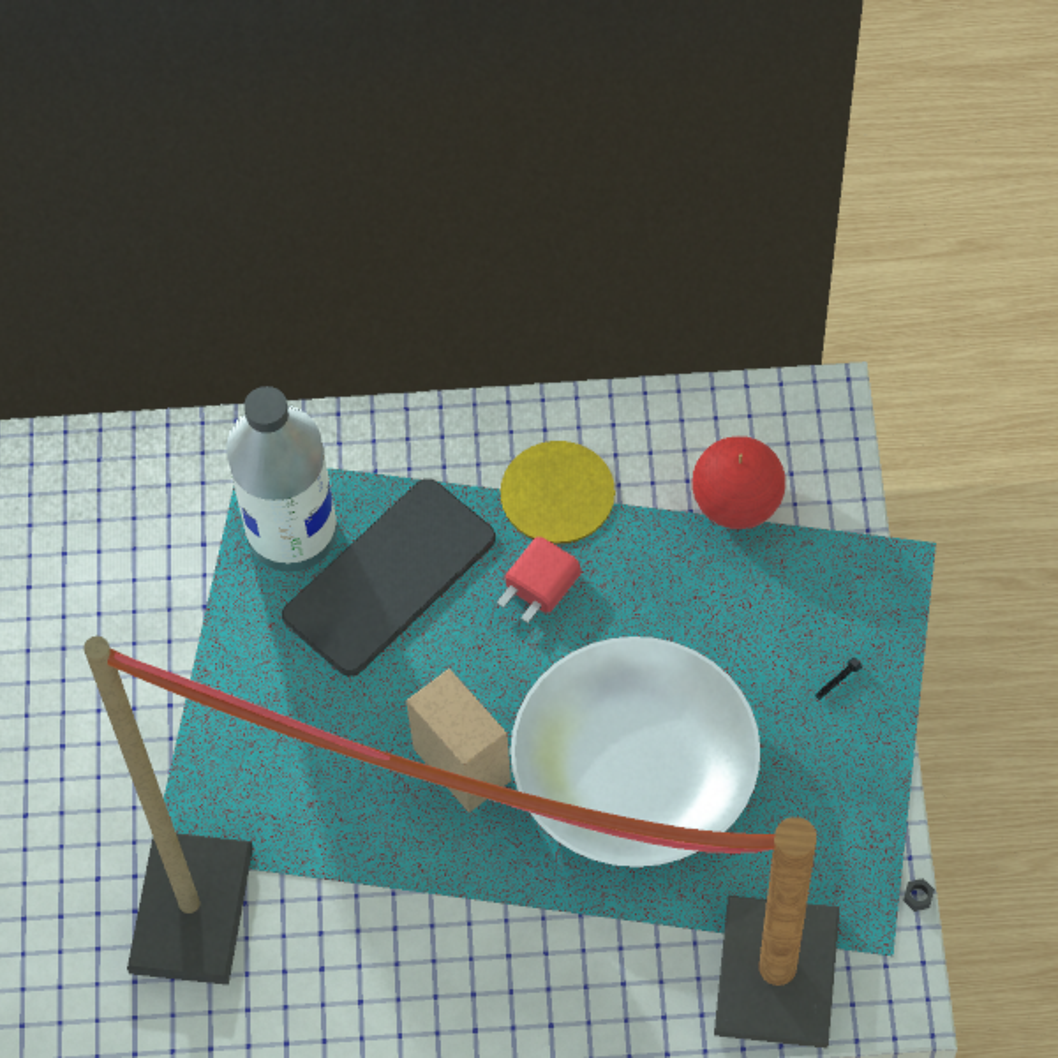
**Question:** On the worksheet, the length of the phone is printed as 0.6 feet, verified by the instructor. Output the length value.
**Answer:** 0.6 feet

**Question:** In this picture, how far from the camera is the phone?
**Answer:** 8.4 feet

